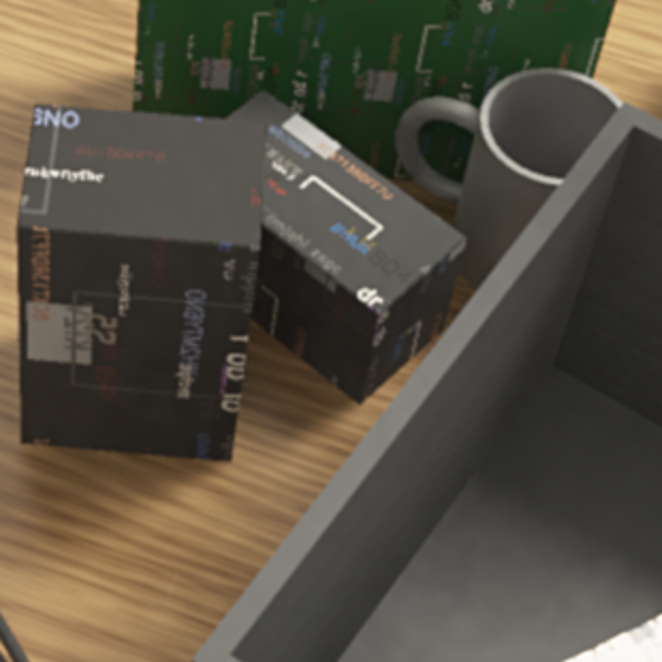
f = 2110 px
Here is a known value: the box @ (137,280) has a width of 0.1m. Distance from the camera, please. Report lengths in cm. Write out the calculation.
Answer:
Actual size = 10.0 cm (given)
Edge pixels: (17, 273), (253, 293)
Size in the image = √((253 − 17)² + (293 − 273)²) = 237 px
Distance from the camera = focal length × actual size / size in the image = 2110 × 10.0 / 237 = 89.0 cm
